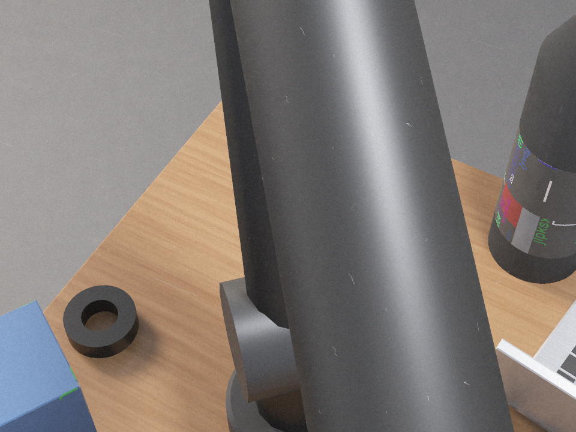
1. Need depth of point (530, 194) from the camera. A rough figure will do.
79 cm.
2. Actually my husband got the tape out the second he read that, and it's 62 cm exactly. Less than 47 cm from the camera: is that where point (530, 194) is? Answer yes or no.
No.
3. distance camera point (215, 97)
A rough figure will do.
164 cm.
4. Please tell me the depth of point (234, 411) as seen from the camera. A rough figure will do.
59 cm.
